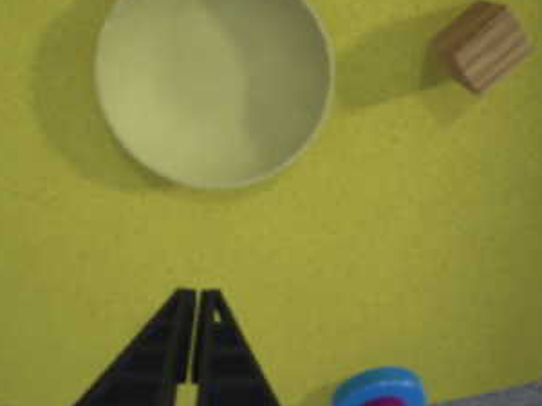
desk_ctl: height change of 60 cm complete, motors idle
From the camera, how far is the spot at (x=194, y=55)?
Around 28.1 cm
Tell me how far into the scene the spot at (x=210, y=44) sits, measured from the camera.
Around 27.8 cm
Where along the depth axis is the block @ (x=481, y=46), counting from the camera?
Around 24.5 cm
